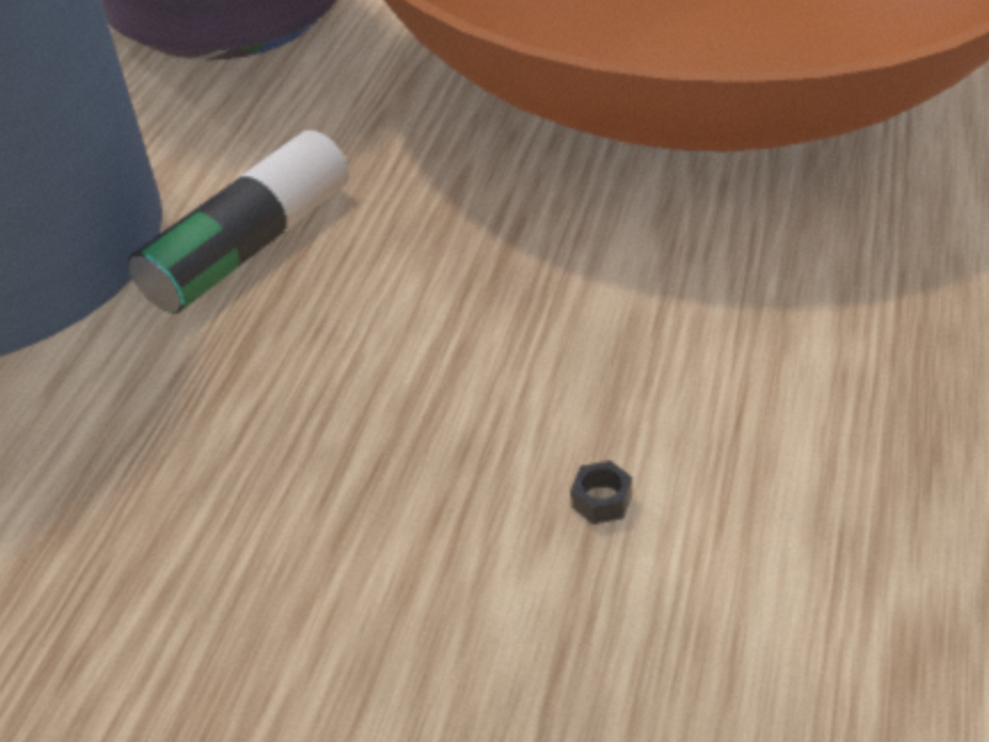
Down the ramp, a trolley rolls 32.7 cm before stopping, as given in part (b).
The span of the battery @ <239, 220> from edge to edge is 1.4 cm.
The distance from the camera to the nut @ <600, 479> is 23 cm.
